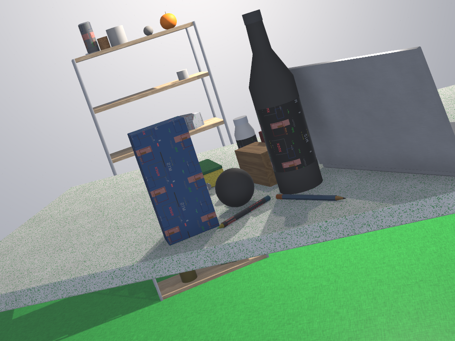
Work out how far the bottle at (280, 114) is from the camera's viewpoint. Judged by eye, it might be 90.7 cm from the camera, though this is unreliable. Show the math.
True size ~ 30.1 cm
Edges: (251, 12), (302, 192)
Size in pixels = sqrt((302 - 251)**2 + (192 - 12)**2) = 187 px
Focal length ~ 590 px
Distance = focal length * true size / size in pixels = 590 * 30.1 / 187 = 95.0 cm
